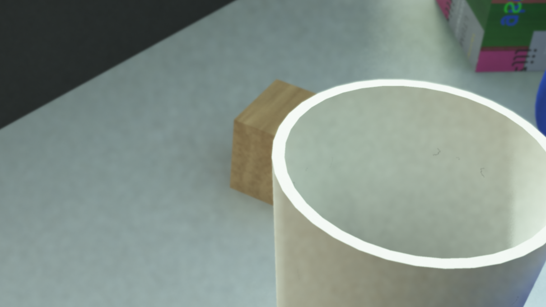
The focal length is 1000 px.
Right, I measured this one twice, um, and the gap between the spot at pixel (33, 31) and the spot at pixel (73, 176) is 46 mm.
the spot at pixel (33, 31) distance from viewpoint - 297 mm
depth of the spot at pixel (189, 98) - 324 mm
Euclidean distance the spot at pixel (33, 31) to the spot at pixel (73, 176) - 46 mm
